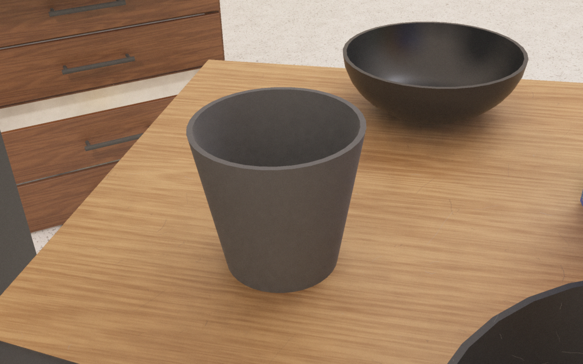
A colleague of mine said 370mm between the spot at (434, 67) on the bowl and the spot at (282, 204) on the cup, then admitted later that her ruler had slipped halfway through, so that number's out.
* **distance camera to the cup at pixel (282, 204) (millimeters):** 309
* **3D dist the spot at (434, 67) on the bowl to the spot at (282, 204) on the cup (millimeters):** 306
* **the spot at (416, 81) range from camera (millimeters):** 563
